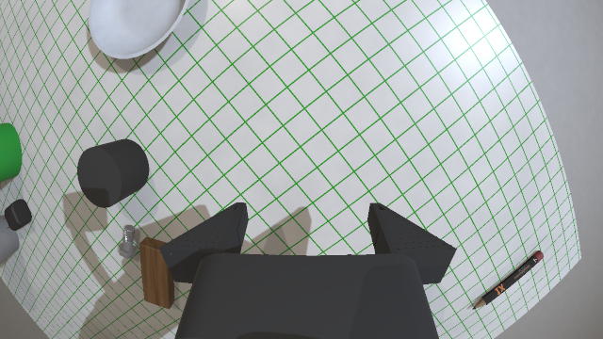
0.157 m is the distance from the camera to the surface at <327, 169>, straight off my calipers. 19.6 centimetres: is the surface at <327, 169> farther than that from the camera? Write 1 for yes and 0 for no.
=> 0
